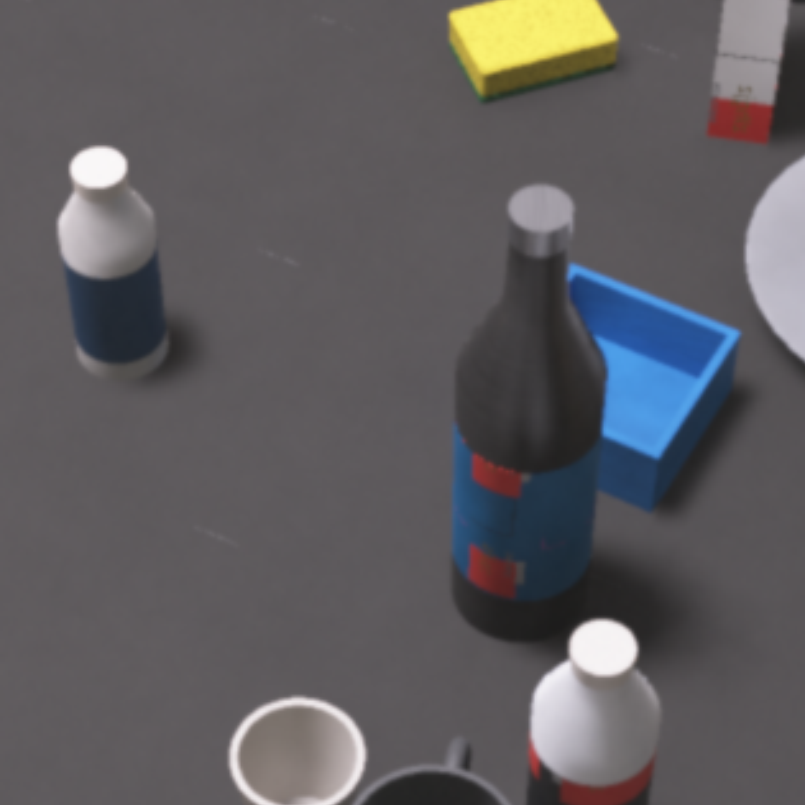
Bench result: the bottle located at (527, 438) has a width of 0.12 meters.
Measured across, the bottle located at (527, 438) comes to 0.12 meters.
